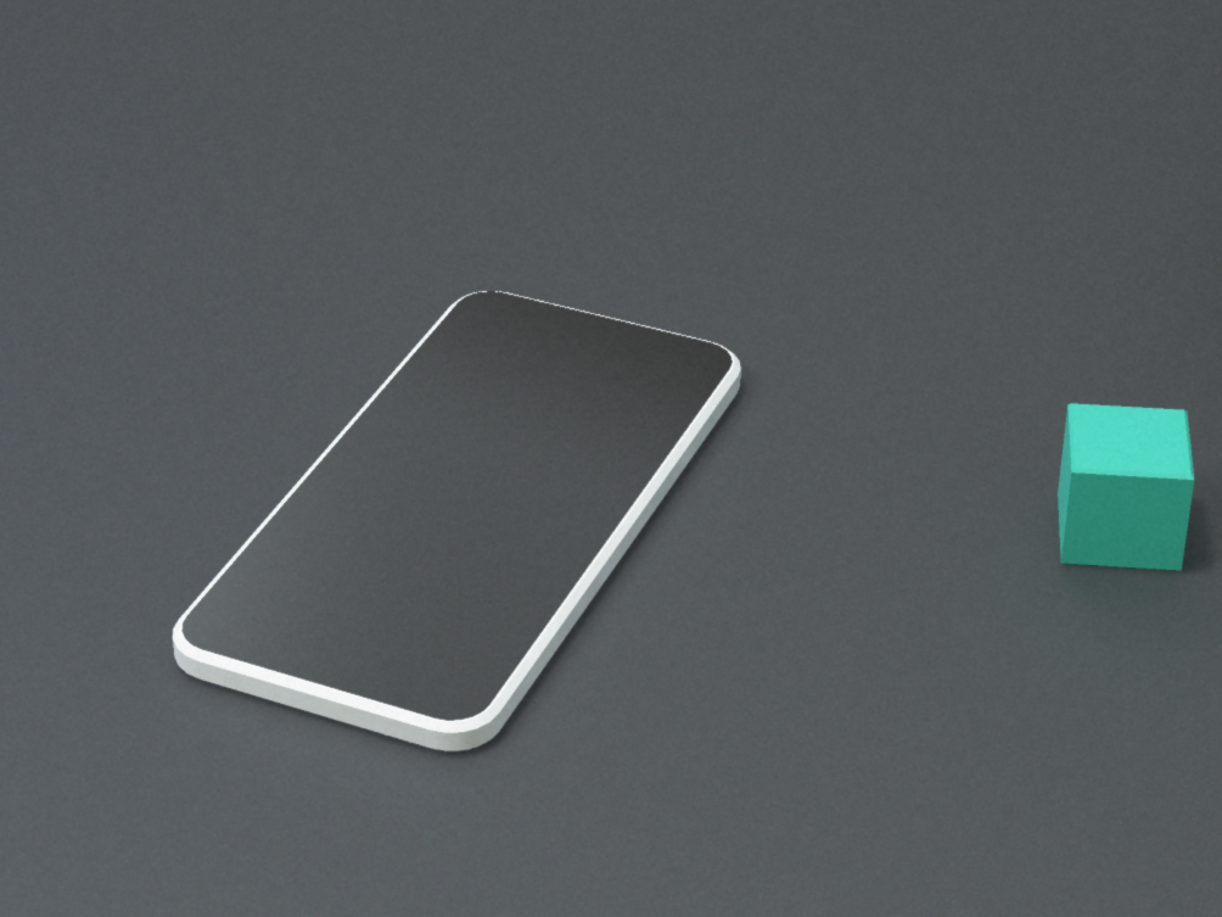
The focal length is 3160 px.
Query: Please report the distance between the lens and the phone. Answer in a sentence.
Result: The range from the camera to the phone is 714 mm.
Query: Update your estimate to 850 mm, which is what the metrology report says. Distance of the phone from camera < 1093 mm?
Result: Yep
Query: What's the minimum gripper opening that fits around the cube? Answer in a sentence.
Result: In reality, the cube is 34 mm wide.
